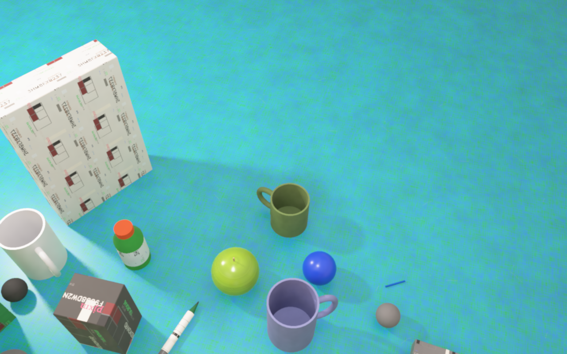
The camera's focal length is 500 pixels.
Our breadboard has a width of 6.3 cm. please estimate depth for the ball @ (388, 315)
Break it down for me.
Actual span ≈ 3.8 cm
Endpoints: (375, 315), (400, 315)
Span in the image = 400 - 375 = 25 px
Depth = focal length × actual span / span in the image = 500 × 3.8 / 25 = 76.0 cm
